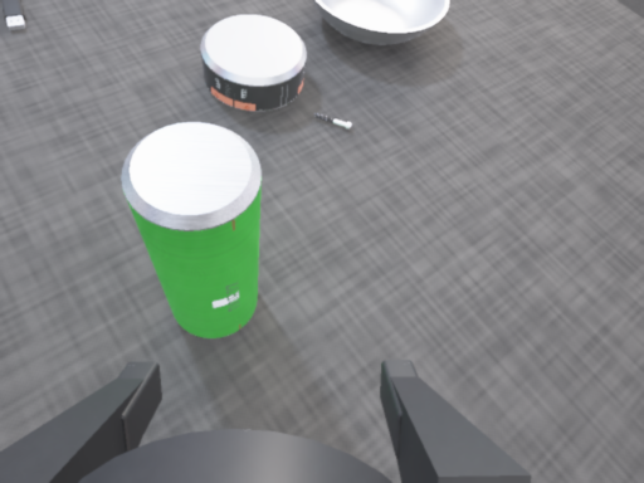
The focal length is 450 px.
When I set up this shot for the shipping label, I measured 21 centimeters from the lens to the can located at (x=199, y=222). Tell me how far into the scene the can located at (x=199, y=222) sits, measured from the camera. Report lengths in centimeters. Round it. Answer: 21 centimeters
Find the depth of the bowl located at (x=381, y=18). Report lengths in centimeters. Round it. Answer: 58 centimeters
